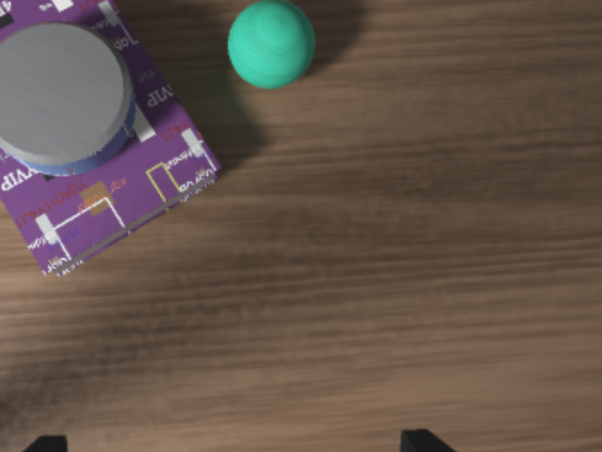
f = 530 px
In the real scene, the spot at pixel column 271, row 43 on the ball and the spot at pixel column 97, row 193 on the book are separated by 0.139m, point to point.
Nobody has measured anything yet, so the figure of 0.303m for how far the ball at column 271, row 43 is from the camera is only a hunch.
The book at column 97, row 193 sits 0.304m from the camera.
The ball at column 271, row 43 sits 0.319m from the camera.
